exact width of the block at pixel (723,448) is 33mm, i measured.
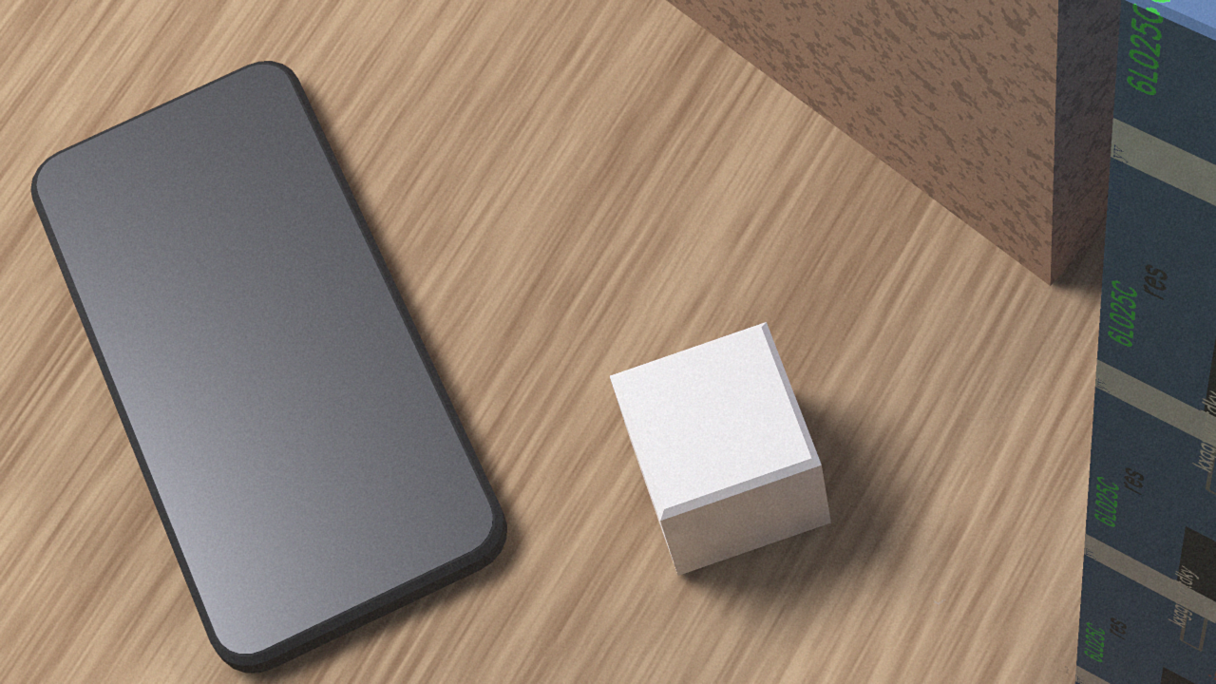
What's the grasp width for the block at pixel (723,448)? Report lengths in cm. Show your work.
Actual span = 3.3 cm (your figure)
There's nothing to calculate: the width is 3.3 cm.
